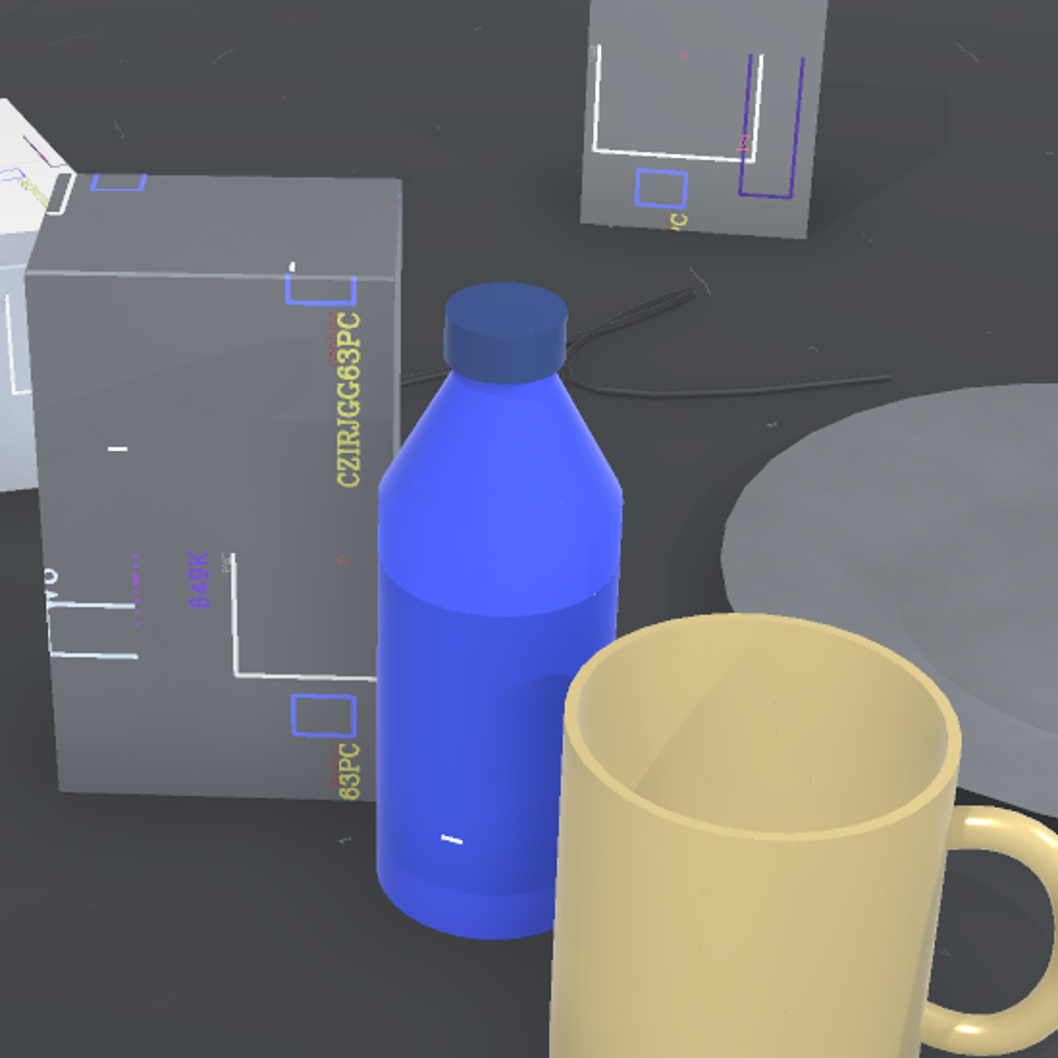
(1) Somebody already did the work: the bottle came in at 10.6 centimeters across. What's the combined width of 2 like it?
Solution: It works out to 21.2 centimeters.
